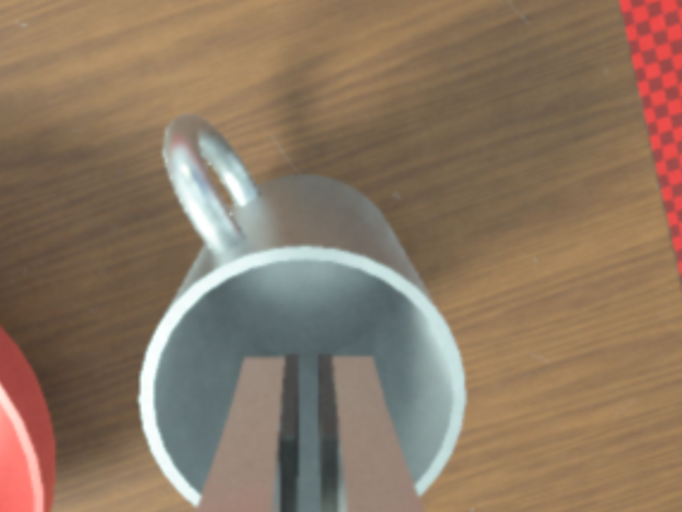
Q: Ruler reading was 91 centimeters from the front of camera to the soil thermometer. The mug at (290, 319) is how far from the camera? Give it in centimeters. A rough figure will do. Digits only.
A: 26
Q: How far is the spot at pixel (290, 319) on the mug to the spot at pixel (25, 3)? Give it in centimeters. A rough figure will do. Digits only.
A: 16
